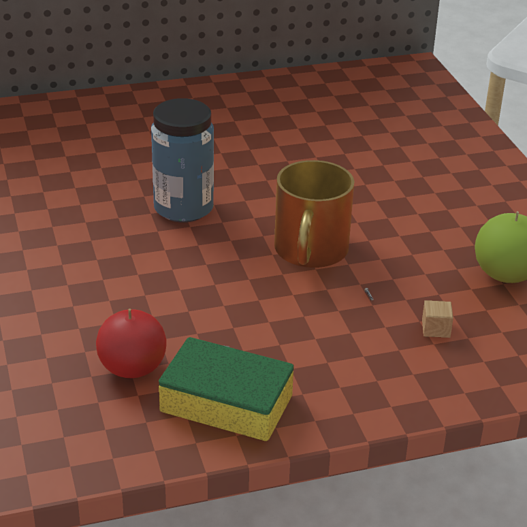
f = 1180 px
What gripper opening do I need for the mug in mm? 76
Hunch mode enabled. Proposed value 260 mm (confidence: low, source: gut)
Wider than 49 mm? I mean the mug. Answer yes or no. Yes
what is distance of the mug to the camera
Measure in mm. 1172
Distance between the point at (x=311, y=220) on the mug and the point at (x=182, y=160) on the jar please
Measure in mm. 158
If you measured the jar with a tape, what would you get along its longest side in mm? 132
